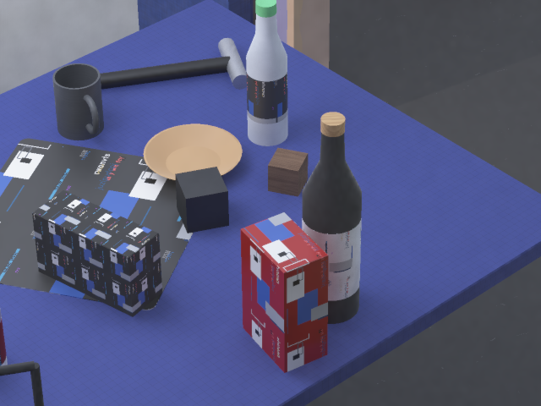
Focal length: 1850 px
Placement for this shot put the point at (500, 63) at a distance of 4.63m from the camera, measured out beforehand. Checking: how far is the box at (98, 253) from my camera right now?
The camera is 2.58m from the box at (98, 253).

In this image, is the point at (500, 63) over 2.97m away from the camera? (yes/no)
yes

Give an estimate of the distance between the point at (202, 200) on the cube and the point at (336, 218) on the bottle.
Straight line: 0.31m.

